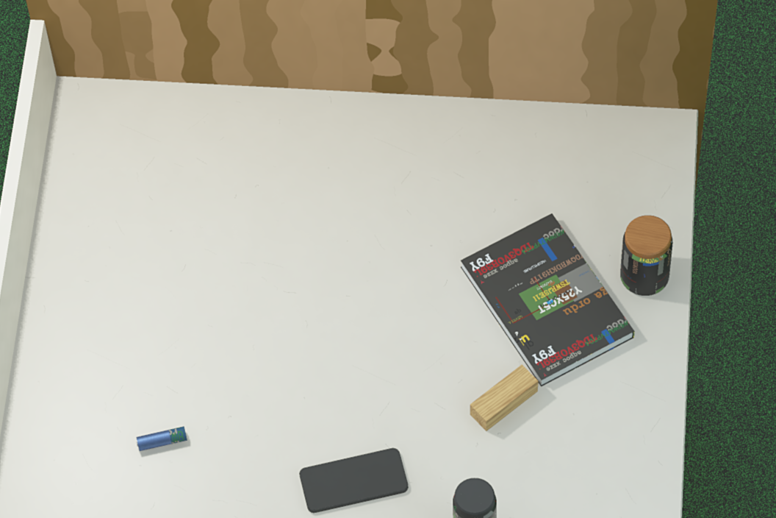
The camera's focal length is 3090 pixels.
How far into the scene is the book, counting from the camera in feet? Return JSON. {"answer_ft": 14.6}
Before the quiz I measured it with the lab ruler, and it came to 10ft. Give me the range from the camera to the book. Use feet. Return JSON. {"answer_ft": 10}
